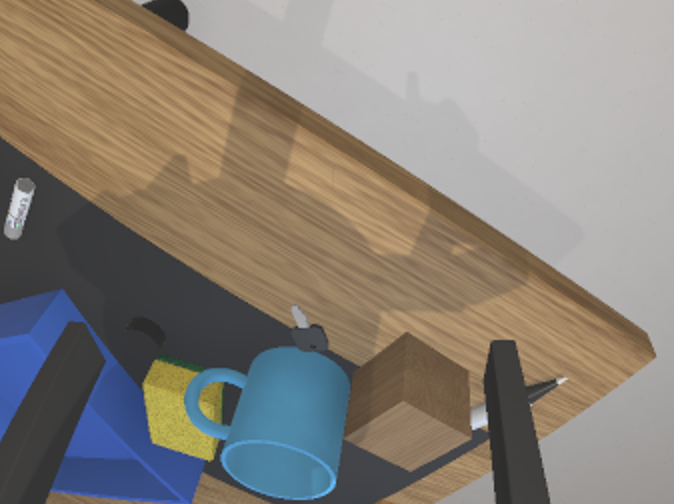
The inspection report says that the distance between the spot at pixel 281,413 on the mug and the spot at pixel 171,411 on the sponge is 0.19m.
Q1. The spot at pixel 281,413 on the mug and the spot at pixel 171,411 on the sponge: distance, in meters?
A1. 0.19m

